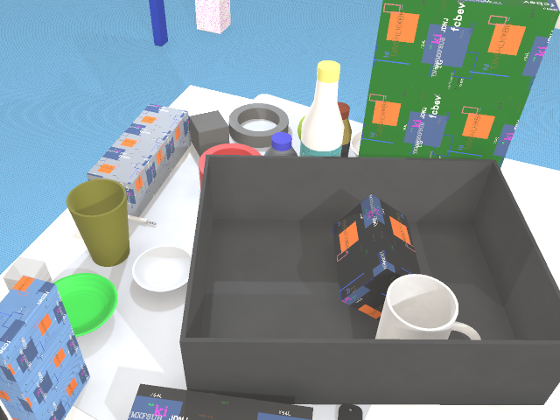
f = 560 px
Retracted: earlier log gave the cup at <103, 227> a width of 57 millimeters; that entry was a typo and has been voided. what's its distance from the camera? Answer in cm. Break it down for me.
True size ≈ 6.6 cm
Opposite edges: (80, 233), (127, 210)
Size in the image = √((127 - 80)² + (233 - 210)²) = 52 px
Distance from the camera = focal length · true size / size in the image = 560 · 6.6 / 52 = 71.1 cm
